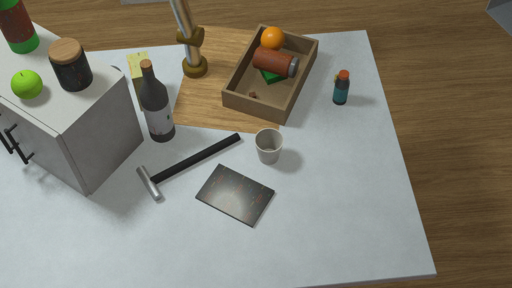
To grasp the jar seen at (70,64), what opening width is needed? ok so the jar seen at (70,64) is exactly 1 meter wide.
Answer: I think there's been a mix-up: it looks like 0.08 meters, not 1 meter.
